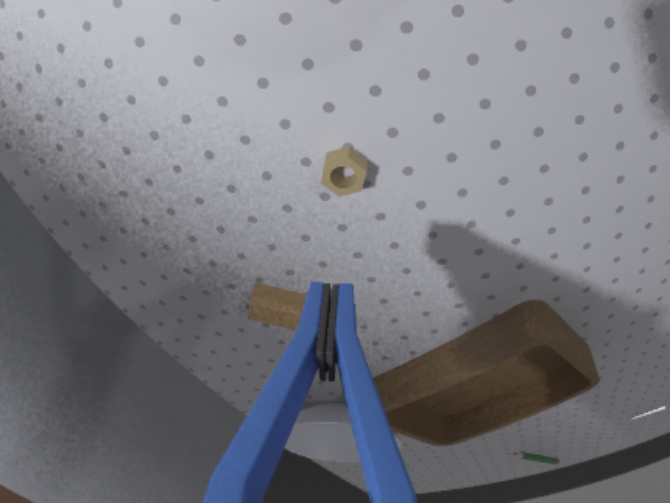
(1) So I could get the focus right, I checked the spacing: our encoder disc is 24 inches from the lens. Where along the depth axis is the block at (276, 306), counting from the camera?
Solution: 9.9 inches
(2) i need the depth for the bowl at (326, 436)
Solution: 16 inches
